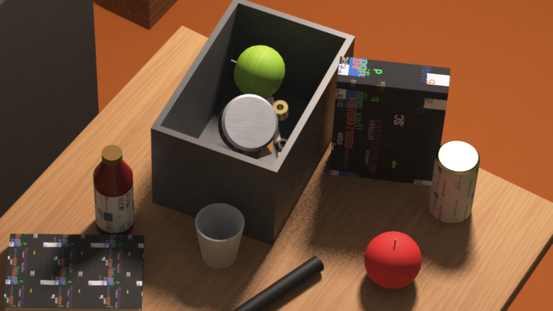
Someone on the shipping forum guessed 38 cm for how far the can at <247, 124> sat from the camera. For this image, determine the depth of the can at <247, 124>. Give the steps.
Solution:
Physical size ≈ 8.8 cm
Endpoints: (225, 143), (270, 104)
Size in pixels = √((270 - 225)² + (143 - 104)²) = 60 px
Focal length ≈ 1970 px
Depth = focal length · physical size / size in pixels = 1970 · 8.8 / 60 = 288.9 cm
